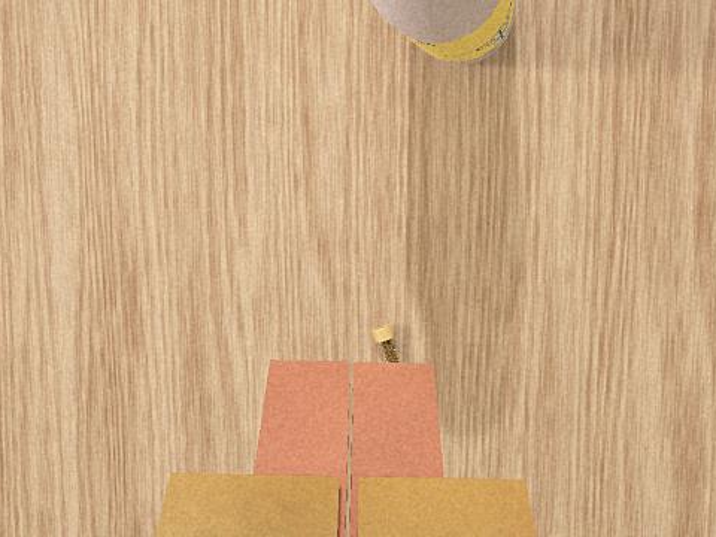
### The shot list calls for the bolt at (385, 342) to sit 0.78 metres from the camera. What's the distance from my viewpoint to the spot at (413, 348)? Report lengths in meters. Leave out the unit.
0.411

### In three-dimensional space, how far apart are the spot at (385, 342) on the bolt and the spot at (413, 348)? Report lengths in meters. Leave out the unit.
0.014

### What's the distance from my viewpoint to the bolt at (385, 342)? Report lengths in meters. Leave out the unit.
0.407

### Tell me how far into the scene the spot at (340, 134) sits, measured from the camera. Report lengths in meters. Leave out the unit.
0.405

